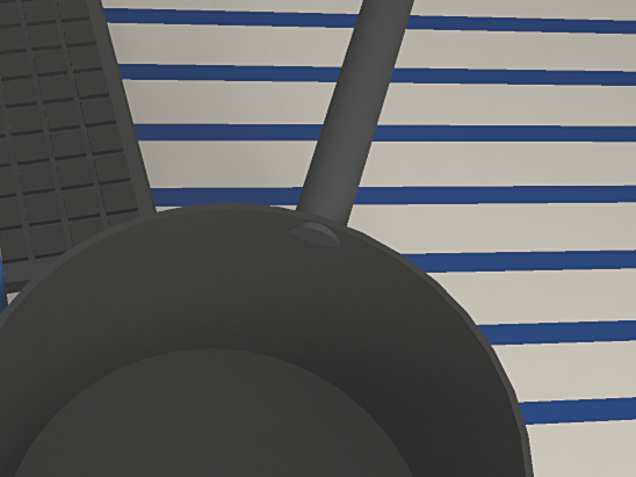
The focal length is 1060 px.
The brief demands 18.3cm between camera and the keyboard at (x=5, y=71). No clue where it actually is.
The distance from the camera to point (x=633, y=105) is 64.9cm.
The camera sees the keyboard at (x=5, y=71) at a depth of 55.9cm.
